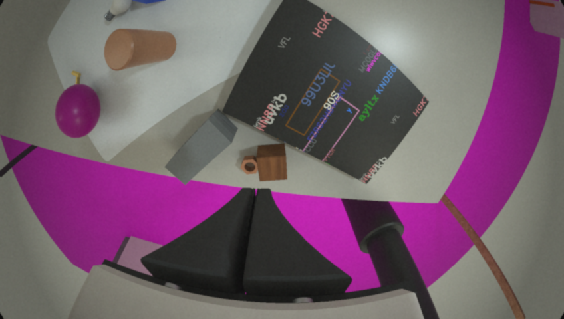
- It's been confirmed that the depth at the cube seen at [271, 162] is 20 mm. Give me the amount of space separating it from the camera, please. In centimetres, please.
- It looks closer to 20 cm, so I'd double-check that 20 mm.
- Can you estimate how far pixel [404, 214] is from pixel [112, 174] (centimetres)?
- 258.5 cm
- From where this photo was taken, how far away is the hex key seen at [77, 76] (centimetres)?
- 14.8 cm
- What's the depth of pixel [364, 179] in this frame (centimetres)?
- 23.1 cm
